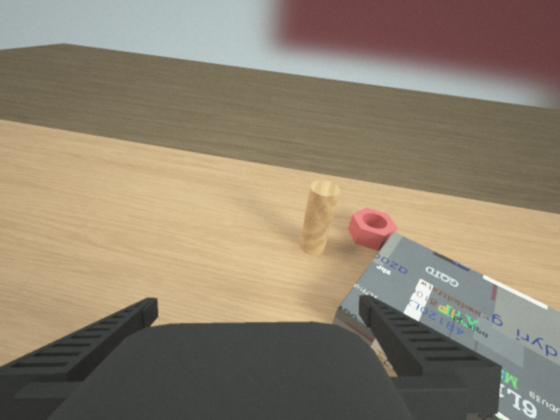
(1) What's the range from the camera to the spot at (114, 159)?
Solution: 35.9 cm
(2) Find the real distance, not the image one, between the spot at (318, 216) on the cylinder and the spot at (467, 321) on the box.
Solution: 12.4 cm
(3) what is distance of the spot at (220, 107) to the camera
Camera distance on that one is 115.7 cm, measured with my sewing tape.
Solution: 115.7 cm
